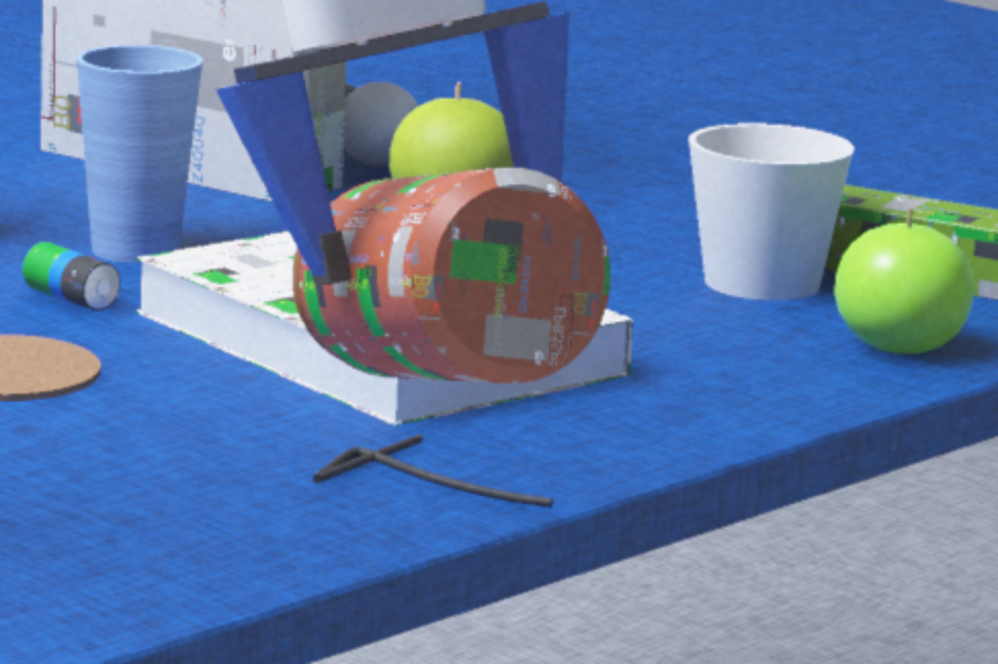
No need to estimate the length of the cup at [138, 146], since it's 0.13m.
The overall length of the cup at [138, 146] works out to 0.13m.
